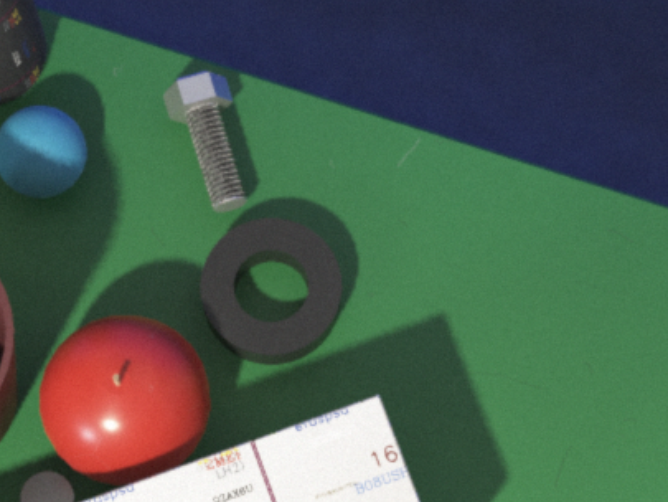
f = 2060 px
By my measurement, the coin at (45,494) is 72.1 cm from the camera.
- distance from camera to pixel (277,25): 145.9 cm.
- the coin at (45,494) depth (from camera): 72.1 cm.
